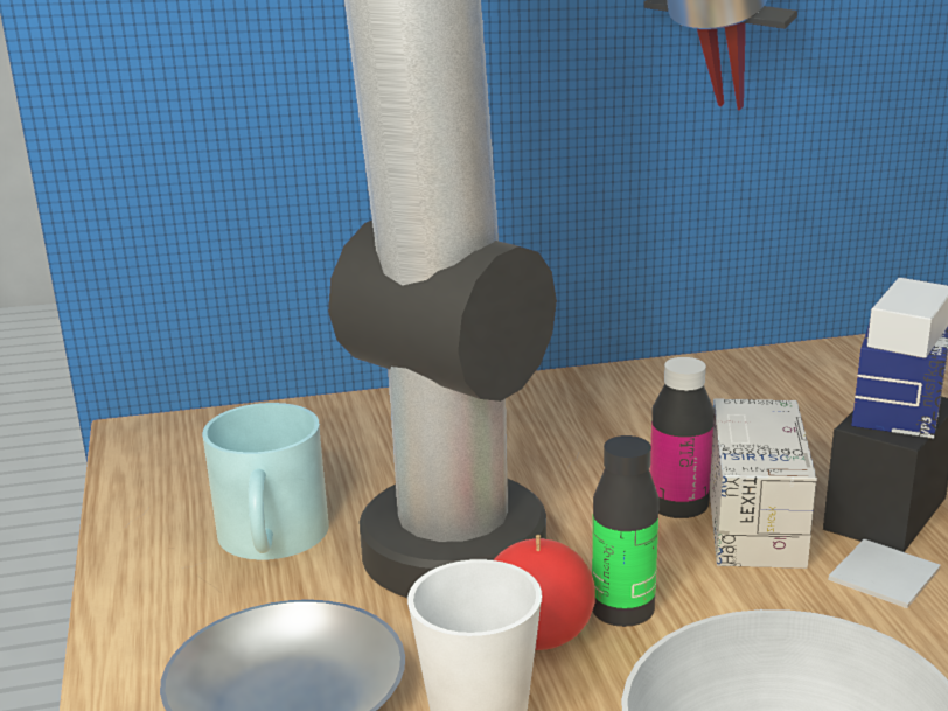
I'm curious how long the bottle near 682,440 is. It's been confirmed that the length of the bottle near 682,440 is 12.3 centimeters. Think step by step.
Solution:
Physical span ~ 12.3 cm (your figure)
There's nothing to calculate: the length is 12.3 cm.
